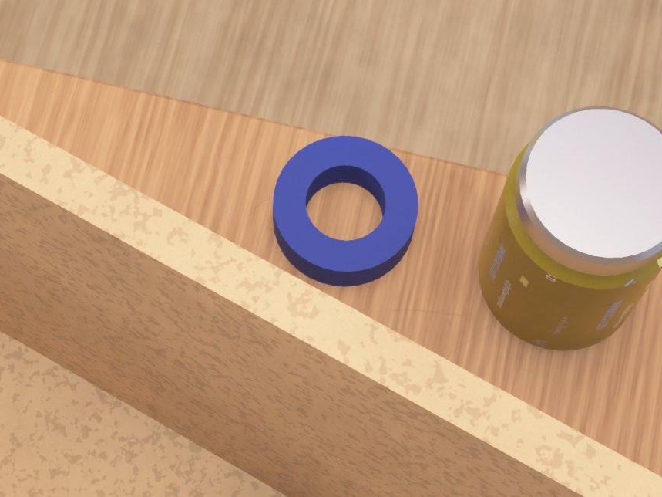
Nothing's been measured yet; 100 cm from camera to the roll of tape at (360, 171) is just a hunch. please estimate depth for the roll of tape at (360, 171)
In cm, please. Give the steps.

Physical size ≈ 5.7 cm
Edge pixels: (273, 211), (417, 211)
Size in pixels = 417 - 273 = 144 px
Focal length ≈ 1610 px
Distance from the camera = focal length × physical size / size in pixels = 1610 × 5.7 / 144 = 63.7 cm
